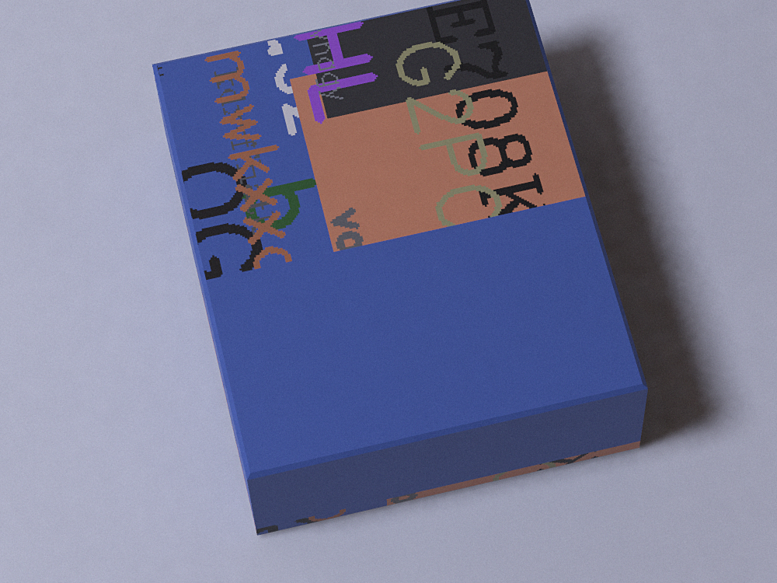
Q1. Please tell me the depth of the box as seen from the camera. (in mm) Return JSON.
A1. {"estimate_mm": 489}

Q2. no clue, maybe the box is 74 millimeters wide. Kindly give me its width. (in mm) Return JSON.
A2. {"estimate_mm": 71}

